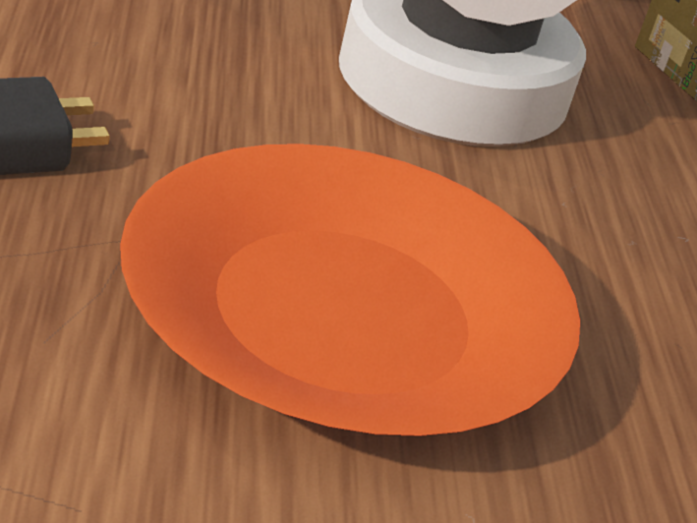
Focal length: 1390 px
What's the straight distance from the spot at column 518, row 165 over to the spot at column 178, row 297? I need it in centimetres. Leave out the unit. 19.5
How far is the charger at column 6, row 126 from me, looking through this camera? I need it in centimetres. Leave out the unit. 49.9
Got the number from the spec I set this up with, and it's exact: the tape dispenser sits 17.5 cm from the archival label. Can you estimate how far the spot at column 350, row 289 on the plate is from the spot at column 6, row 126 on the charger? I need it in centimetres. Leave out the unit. 13.9
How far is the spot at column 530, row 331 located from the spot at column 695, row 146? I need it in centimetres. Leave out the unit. 20.1
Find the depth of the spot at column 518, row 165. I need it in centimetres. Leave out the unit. 59.2
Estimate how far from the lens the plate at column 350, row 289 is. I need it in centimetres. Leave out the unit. 49.1
